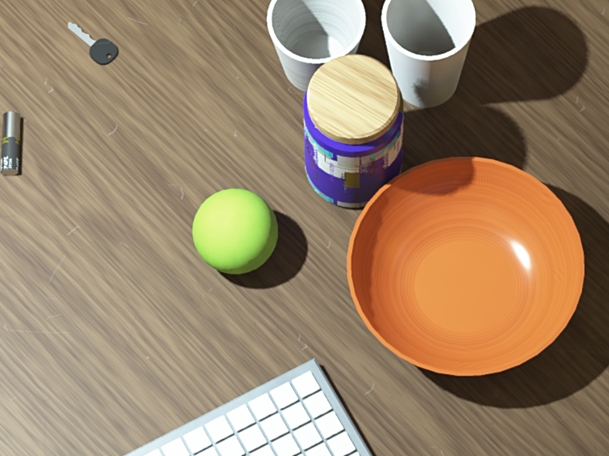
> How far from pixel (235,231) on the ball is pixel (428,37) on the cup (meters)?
Approximately 0.24m.
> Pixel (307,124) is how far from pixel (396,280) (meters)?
Estimated: 0.15m.
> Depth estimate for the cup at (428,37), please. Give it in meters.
Depth: 3.3m.
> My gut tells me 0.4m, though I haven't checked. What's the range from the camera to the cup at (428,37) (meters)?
Around 3.3m.
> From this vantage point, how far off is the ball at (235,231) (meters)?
That's 3.19m.
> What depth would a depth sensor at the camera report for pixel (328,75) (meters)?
3.17m.
